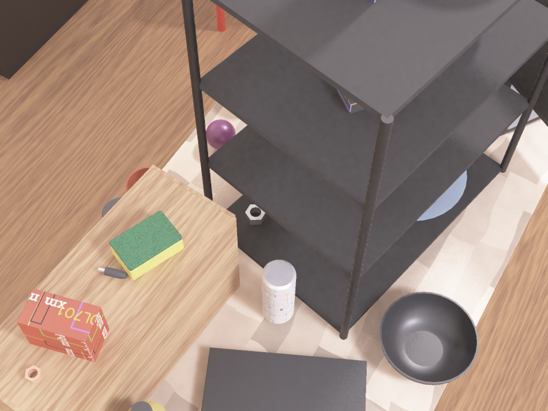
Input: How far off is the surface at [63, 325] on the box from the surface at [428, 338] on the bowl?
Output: 61 cm.
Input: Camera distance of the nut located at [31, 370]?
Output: 109.1 cm.
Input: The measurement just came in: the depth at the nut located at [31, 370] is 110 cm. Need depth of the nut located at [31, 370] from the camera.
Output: 110 cm.
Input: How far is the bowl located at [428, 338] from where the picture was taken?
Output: 137.3 cm.
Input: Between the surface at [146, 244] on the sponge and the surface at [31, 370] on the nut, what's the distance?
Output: 22.8 cm.
